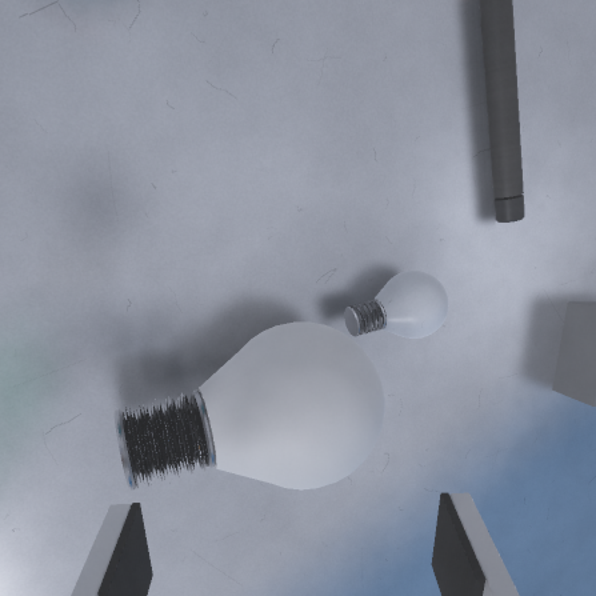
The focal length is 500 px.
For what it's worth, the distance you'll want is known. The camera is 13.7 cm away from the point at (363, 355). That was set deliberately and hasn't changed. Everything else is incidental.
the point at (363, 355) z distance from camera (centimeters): 13.7
